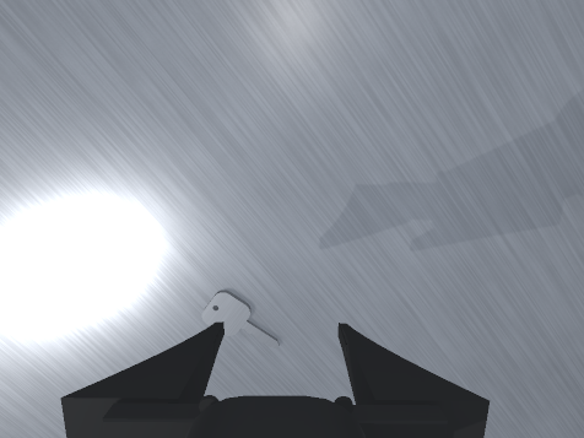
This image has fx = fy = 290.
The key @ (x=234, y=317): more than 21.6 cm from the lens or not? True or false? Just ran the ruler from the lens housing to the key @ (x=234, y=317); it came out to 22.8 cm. True
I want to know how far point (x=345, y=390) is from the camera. Roughly 24.9 cm
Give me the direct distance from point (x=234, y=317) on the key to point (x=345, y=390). Roughly 11.8 cm
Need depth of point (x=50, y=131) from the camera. Roughly 20.2 cm
